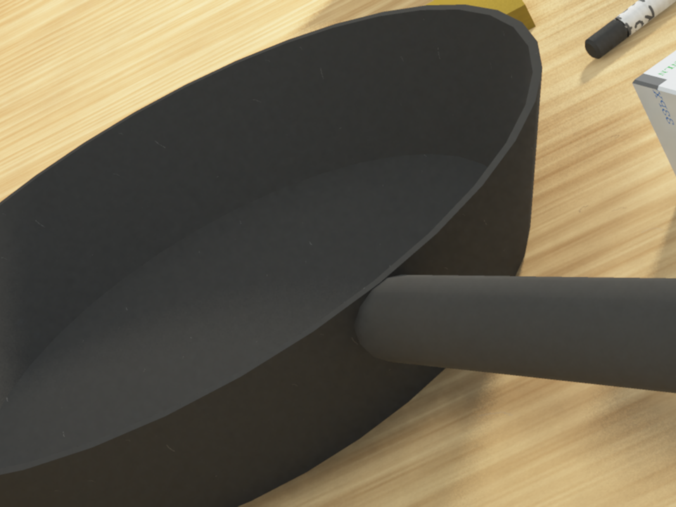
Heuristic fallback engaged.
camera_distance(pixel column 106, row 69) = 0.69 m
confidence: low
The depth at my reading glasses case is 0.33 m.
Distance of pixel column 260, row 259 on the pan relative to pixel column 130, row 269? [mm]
The distance from pixel column 260, row 259 on the pan to pixel column 130, row 269 is 65 millimeters.

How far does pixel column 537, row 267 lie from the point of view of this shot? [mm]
Along the camera's viewing axis, pixel column 537, row 267 is 550 millimeters out.

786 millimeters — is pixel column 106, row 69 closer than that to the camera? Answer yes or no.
No.

